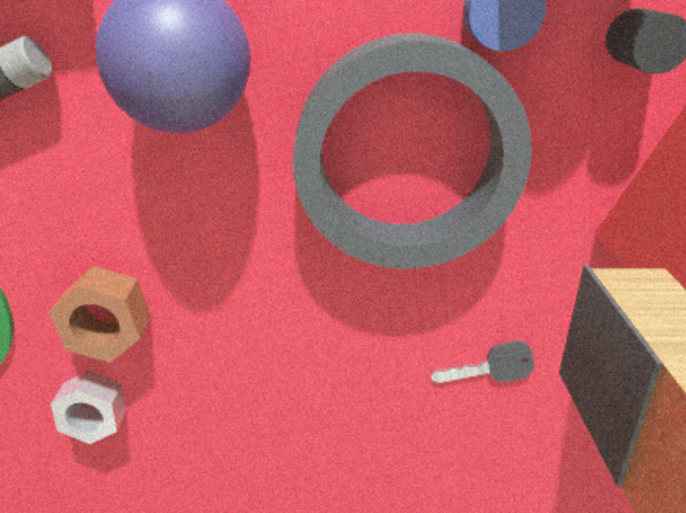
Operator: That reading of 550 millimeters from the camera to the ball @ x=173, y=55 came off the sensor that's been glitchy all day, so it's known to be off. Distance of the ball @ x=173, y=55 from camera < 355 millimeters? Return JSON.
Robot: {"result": true}
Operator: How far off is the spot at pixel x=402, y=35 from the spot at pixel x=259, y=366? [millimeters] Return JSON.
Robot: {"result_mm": 184}
